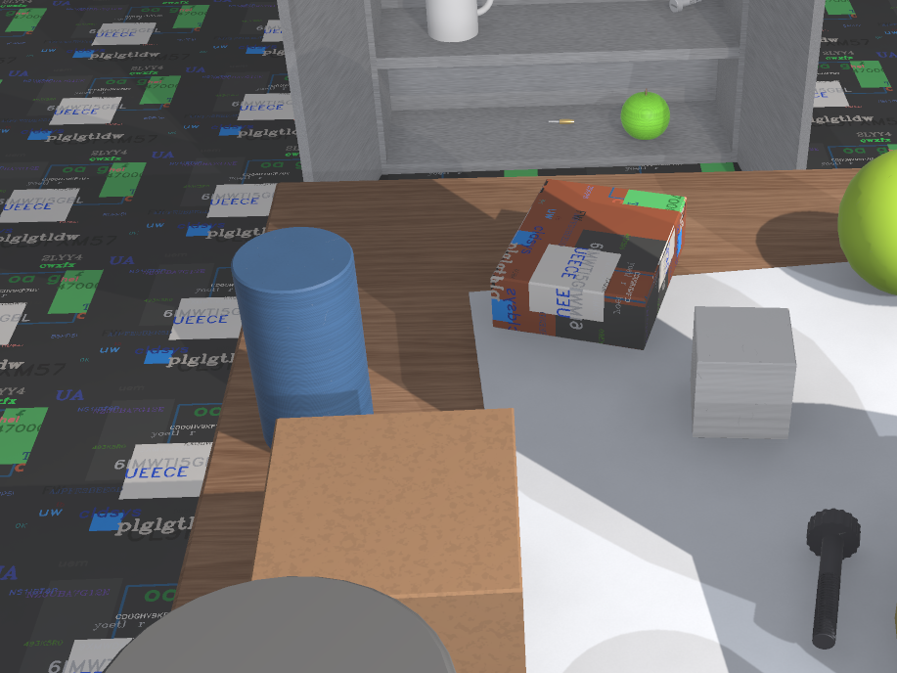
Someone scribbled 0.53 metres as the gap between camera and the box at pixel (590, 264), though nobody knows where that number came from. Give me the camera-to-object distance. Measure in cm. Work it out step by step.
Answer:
Physical size ≈ 7.6 cm
Edge pixels: (506, 249), (672, 274)
Size in pixels = √((672 − 506)² + (274 − 249)²) = 168 px
Focal length ≈ 1380 px
Depth = focal length × physical size ÷ size in pixels = 1380 × 7.6 ÷ 168 = 62.4 cm
